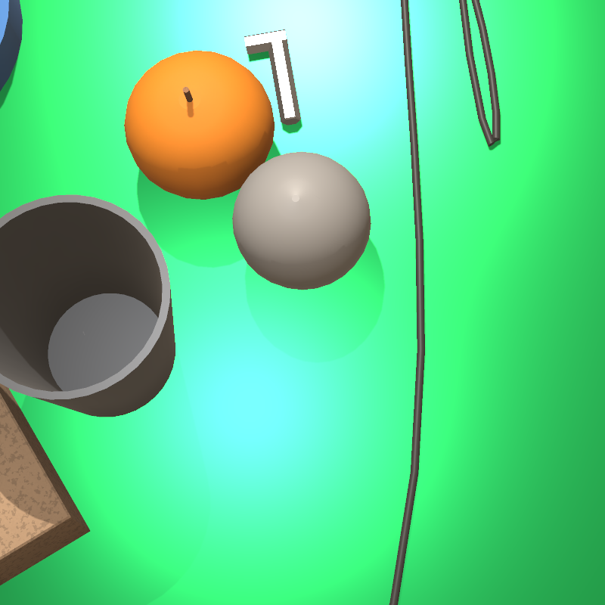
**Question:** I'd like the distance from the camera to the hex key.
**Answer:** The hex key is at a depth of 76.6 centimetres.

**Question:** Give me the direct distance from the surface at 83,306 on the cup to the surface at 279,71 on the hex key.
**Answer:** The vector from the surface at 83,306 on the cup to the surface at 279,71 on the hex key has a length of 13.2 centimetres.

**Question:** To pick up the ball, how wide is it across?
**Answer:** The width of the ball is 5.6 centimetres.

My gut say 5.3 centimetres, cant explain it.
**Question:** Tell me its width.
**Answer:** Measured across, the ball comes to 5.6 centimetres.

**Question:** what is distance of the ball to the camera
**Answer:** The ball has a depth from the camera of 69.7 centimetres.

